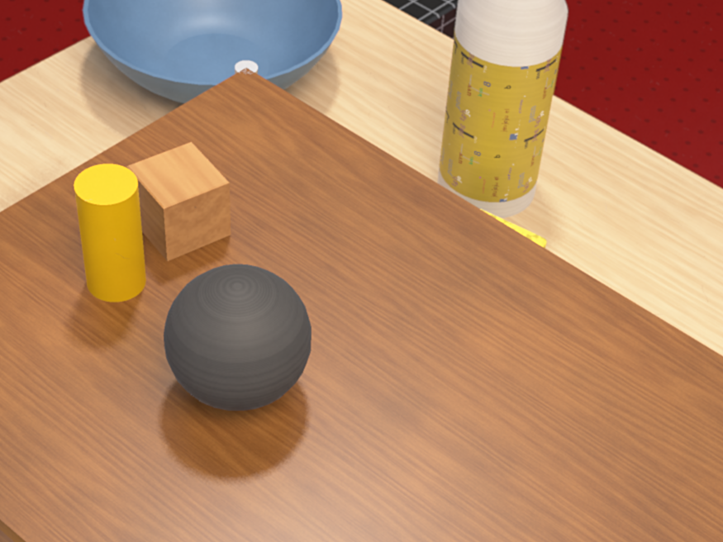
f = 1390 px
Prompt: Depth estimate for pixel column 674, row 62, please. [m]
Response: ~2.53 meters

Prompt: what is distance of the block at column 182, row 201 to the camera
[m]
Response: ~0.592 meters

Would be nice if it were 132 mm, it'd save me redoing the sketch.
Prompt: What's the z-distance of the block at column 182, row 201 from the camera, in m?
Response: ~0.592 meters

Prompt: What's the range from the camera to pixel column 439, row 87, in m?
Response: ~1.032 meters

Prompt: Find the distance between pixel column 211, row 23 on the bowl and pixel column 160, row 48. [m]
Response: ~0.048 meters

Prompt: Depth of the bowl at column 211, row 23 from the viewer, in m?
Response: ~1.064 meters

